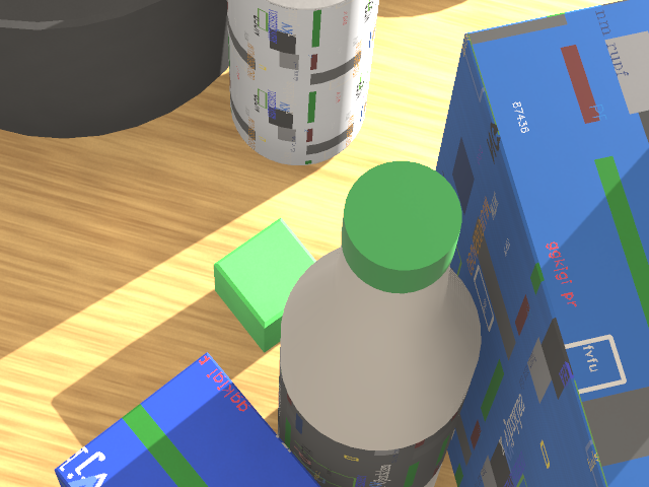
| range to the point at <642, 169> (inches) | 20 |
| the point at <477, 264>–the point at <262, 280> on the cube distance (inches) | 5 |
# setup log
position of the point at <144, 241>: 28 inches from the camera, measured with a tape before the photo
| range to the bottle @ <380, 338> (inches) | 20 |
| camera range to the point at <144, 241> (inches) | 28 |
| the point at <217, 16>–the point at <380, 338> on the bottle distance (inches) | 8 |
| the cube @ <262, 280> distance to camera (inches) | 27 |
